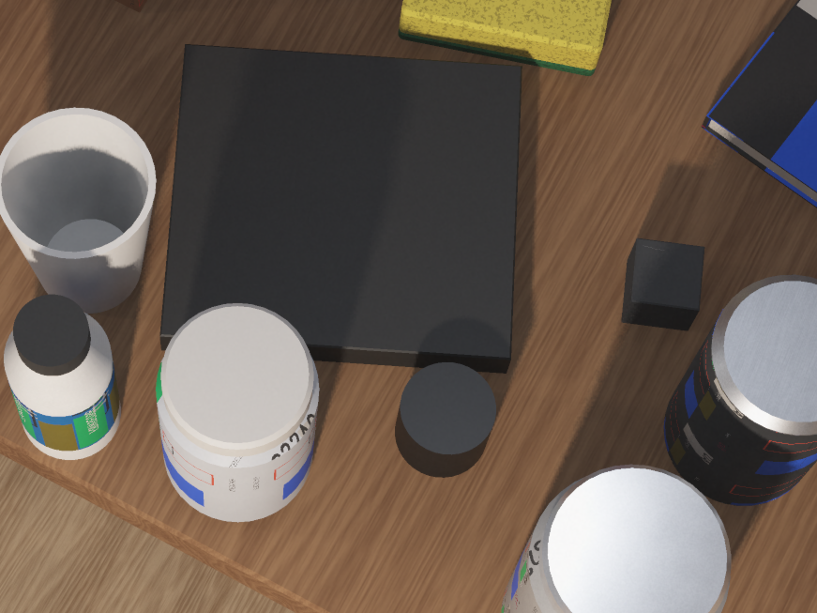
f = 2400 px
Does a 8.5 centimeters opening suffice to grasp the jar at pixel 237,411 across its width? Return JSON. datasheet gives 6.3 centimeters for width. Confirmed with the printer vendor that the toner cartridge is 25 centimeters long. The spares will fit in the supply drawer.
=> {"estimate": true}
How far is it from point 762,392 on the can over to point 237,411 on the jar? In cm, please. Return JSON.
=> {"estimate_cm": 20.4}
